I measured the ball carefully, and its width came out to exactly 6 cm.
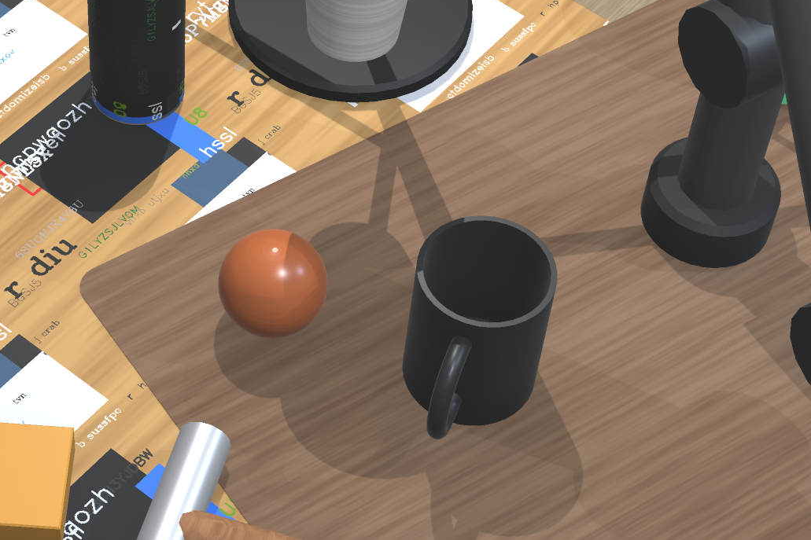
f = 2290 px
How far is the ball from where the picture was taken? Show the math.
Actual size ≈ 6.0 cm (your figure)
Edges: (230, 317), (315, 250)
Size in the image = √((315 − 230)² + (317 − 250)²) = 108 px
Depth = focal length × actual size ÷ size in the image = 2290 × 6.0 ÷ 108 = 127.2 cm
